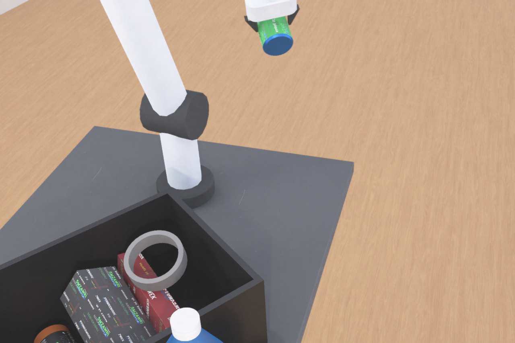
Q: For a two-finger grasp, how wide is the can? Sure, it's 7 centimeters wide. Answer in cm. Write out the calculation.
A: Physical size ≈ 7.0 cm (your figure)
There's nothing to calculate: the width is 7.0 cm.
